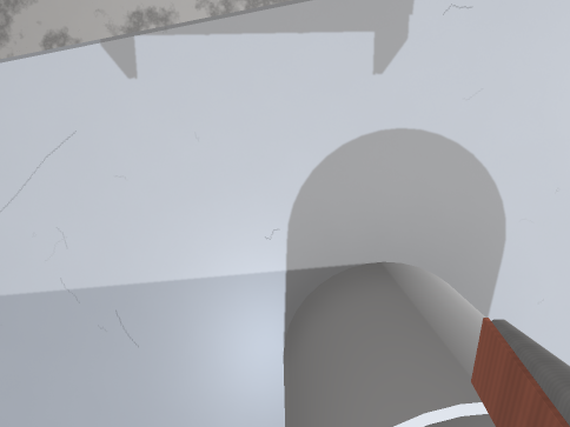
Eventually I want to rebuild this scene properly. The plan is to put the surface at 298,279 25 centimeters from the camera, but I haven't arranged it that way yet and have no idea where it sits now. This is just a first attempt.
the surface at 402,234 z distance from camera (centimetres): 19.3
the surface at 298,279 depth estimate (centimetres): 19.6
